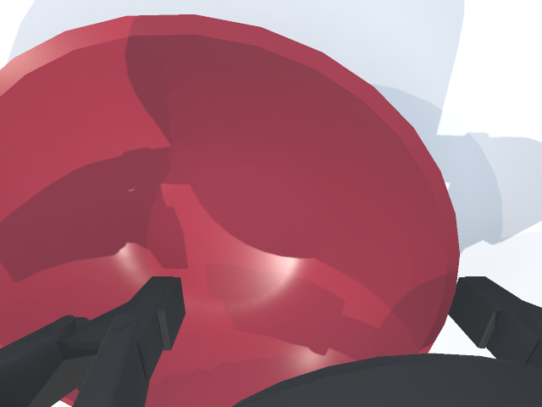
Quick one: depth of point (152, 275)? approximately 0.103 meters
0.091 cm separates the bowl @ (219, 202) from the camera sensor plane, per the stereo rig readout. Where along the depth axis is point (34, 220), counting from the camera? approximately 0.075 meters
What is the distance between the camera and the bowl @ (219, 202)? Roughly 0.091 meters. The 0.091 cm figure must have the wrong number or unit.
